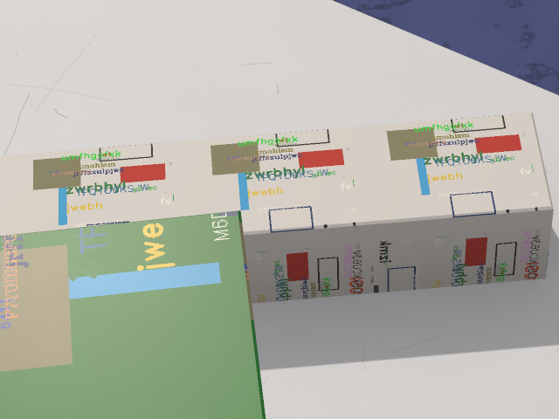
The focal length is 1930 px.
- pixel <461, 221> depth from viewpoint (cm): 66.1
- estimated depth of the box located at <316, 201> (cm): 66.5
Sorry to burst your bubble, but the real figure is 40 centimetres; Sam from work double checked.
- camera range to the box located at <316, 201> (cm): 40
